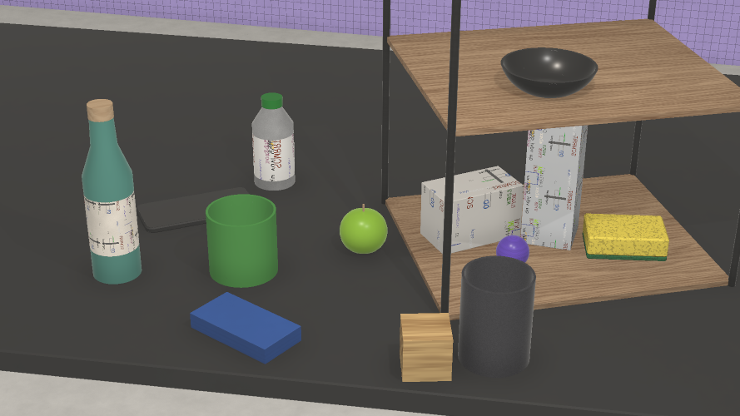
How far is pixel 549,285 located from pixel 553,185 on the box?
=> 0.4 ft.
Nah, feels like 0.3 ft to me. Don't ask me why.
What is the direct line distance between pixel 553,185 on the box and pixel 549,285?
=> 0.4 ft.
